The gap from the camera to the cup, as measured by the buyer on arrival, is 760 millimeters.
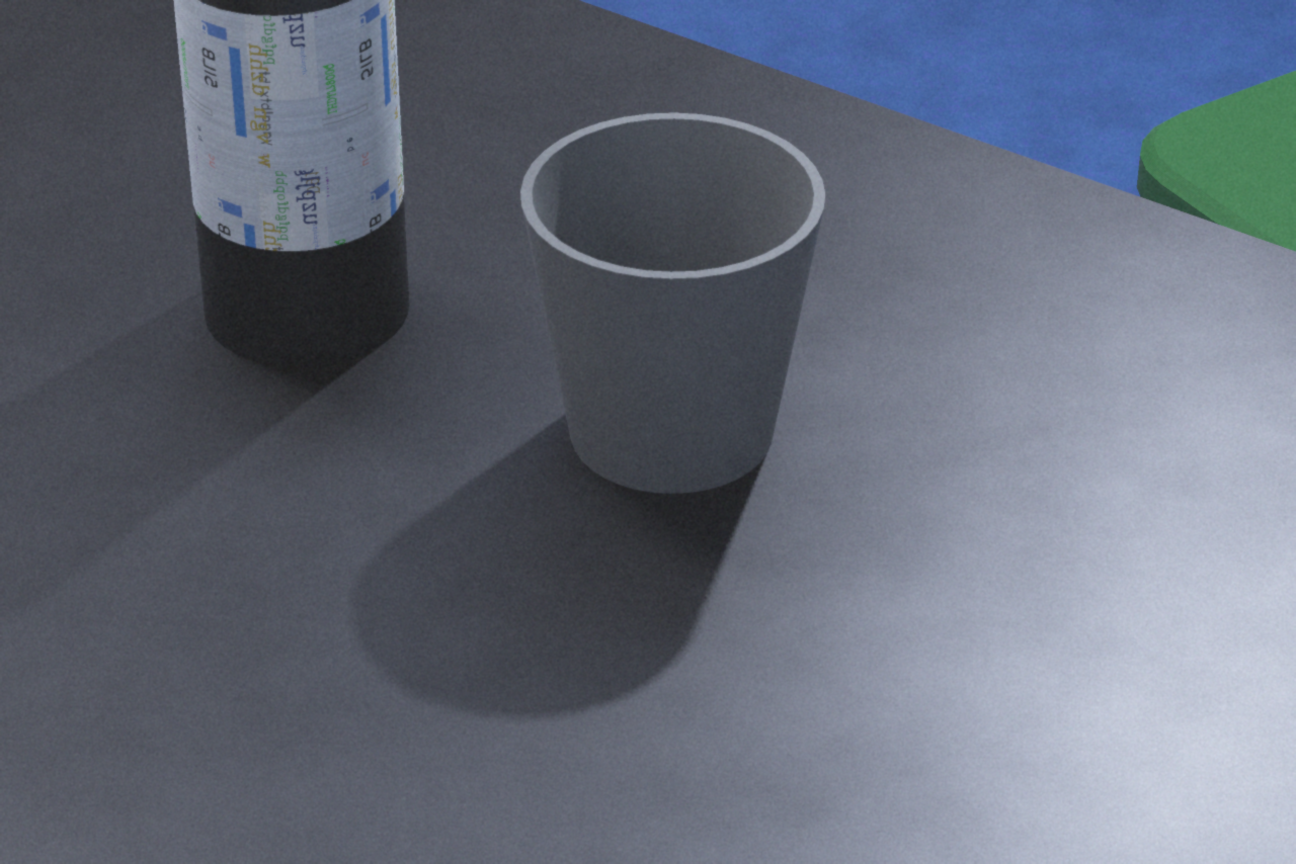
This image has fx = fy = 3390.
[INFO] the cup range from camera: 760 millimeters
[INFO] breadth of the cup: 61 millimeters
